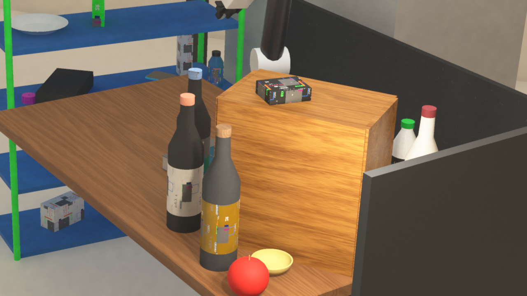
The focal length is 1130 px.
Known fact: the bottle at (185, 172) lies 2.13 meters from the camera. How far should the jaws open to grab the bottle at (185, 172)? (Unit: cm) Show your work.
Depth = 213.0 cm (your figure)
Edges: (167, 162), (203, 163)
Size in pixels = √((203 - 167)² + (163 - 162)²) = 36 px
Real size = depth · size in pixels / focal length = 213.0 · 36 / 1130 = 6.8 cm
